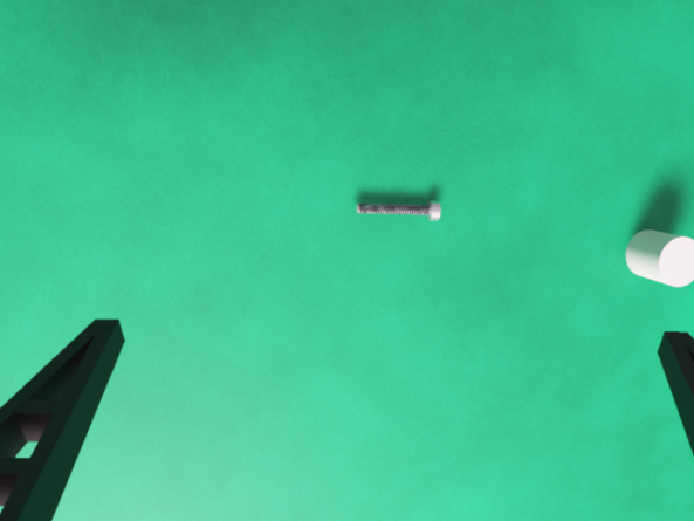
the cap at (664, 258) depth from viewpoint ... 20.9 centimetres
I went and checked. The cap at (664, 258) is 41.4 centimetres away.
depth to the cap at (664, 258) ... 41.4 centimetres
